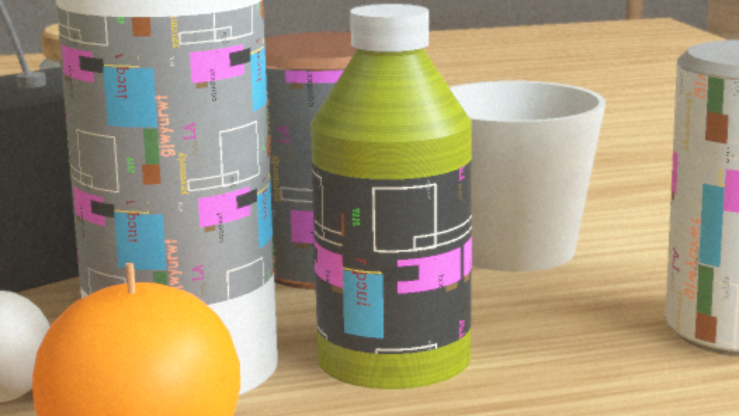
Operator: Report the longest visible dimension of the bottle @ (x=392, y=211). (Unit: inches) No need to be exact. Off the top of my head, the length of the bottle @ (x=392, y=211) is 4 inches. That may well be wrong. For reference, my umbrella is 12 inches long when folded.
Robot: Roughly 6 inches
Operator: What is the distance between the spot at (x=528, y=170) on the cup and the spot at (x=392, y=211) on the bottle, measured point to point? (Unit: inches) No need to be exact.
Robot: Roughly 5 inches
